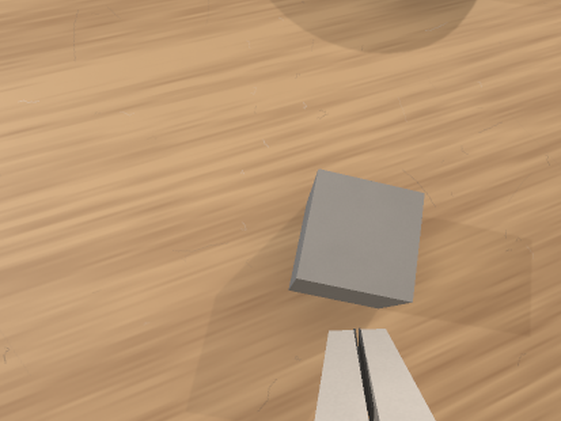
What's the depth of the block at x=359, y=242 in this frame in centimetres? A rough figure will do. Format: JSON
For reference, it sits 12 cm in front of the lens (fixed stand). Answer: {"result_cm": 12}
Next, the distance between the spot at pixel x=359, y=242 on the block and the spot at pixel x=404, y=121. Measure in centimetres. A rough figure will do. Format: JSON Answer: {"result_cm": 8}
